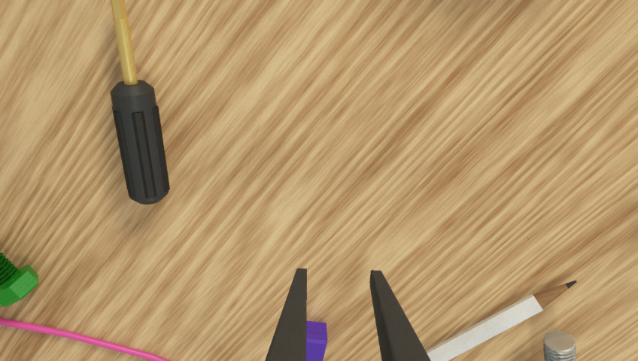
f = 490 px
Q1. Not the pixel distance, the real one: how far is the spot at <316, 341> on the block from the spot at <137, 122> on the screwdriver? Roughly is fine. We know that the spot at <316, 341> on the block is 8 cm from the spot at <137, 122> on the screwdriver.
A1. 8 cm.

